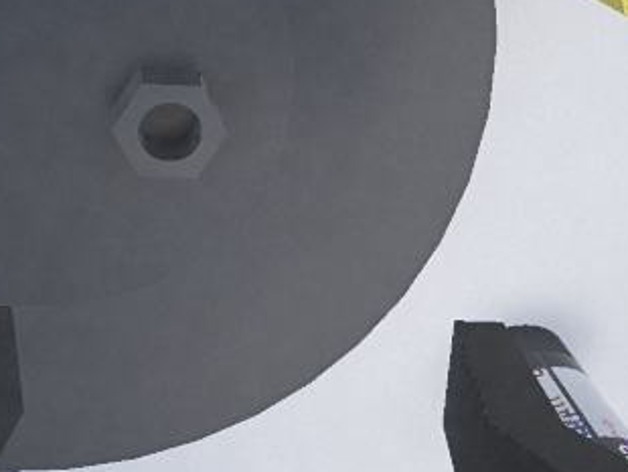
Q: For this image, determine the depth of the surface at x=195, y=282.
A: 25.1 centimeters
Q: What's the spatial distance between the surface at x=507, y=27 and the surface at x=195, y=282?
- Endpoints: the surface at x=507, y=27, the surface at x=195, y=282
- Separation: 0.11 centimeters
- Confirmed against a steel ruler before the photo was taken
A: It looks closer to 11.8 centimeters, so I'd double-check that 0.11 centimeters.
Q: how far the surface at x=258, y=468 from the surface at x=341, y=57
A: 16.1 centimeters
